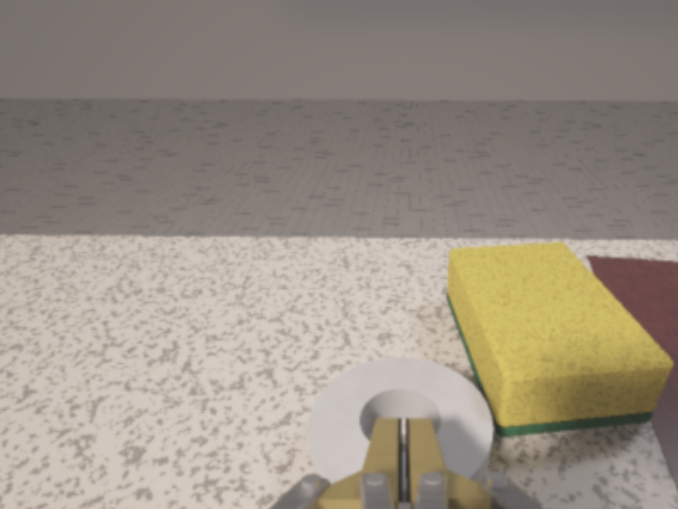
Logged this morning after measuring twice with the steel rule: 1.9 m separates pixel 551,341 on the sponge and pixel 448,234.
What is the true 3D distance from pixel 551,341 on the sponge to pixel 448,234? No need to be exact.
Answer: 1.9 m.
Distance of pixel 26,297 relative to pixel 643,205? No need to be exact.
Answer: Roughly 2.57 m.
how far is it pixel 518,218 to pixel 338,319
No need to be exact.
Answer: Roughly 2.06 m.
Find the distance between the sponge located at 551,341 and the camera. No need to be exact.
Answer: Roughly 0.2 m.
